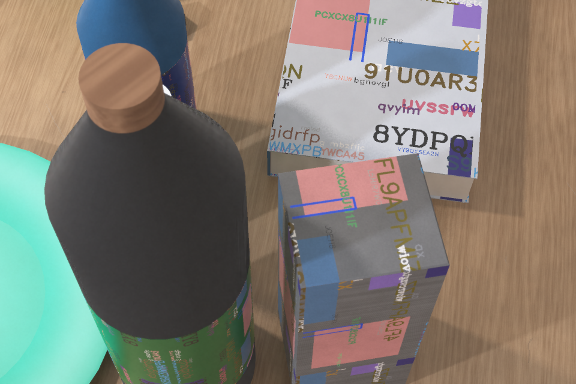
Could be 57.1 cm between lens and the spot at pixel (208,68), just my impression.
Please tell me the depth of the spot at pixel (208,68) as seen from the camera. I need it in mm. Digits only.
735
